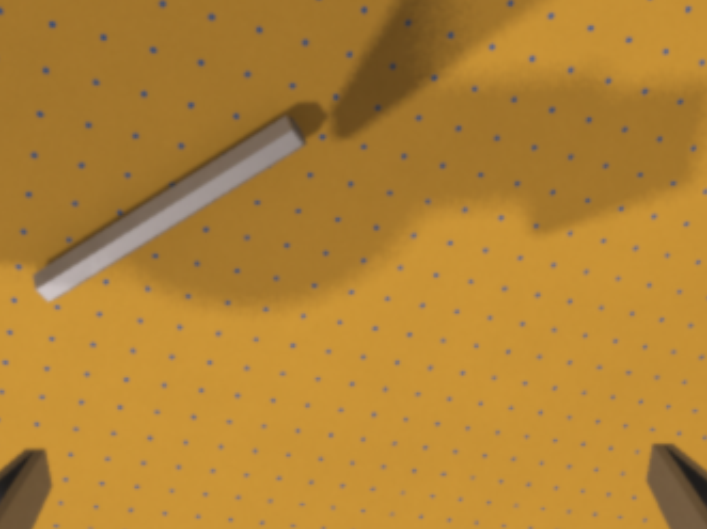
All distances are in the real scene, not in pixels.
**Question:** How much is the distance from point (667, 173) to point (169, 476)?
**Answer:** Approximately 14.7 cm.

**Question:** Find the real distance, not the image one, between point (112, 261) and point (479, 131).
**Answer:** 8.3 cm

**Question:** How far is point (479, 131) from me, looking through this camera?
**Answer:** The depth is 16.8 cm.

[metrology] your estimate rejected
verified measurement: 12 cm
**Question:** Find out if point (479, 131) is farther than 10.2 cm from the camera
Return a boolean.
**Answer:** True

